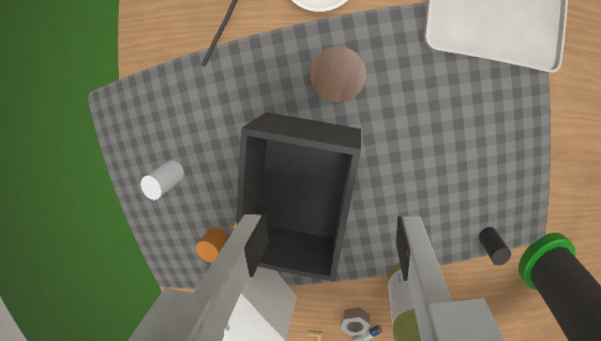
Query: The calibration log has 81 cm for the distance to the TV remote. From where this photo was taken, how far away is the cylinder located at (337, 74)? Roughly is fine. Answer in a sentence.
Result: I'd estimate 29 cm.
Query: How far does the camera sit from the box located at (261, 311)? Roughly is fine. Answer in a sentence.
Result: The camera is 35 cm from the box located at (261, 311).
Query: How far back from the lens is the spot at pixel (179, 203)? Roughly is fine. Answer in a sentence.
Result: I'd say 41 cm.
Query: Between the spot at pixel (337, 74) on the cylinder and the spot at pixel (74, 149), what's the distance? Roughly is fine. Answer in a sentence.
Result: I get 190 cm.
